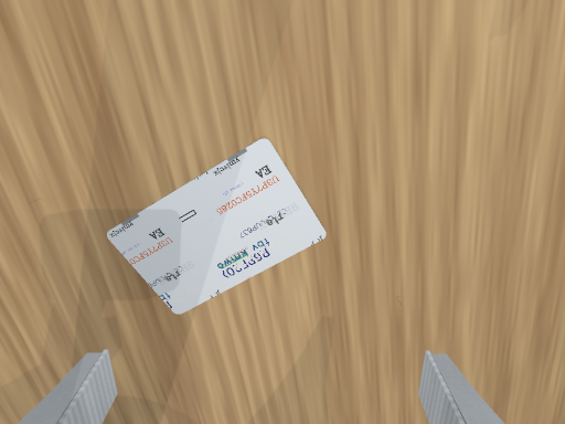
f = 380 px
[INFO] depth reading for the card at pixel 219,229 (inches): 7
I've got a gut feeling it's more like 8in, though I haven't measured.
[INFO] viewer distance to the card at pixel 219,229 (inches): 7
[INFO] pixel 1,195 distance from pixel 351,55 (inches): 6
